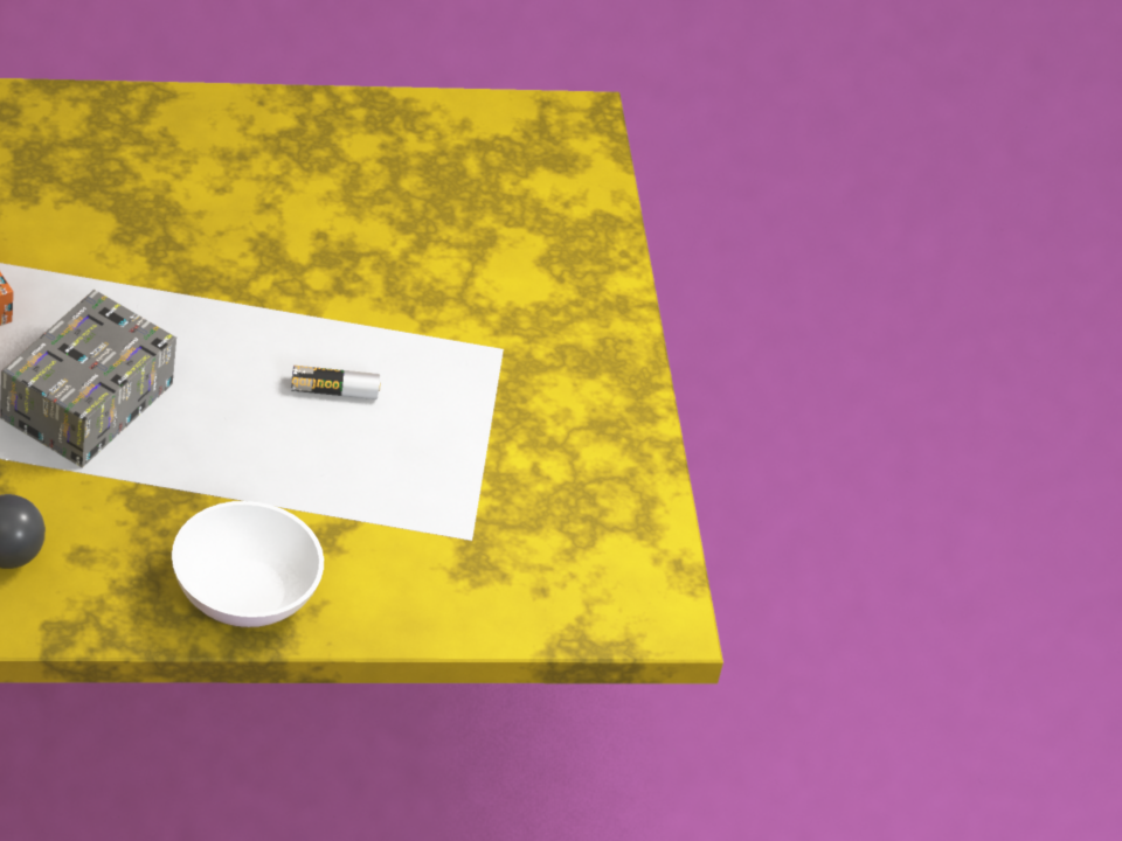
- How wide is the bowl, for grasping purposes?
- 0.11 metres
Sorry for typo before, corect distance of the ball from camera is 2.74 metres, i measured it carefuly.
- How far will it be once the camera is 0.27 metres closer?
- 2.47 metres
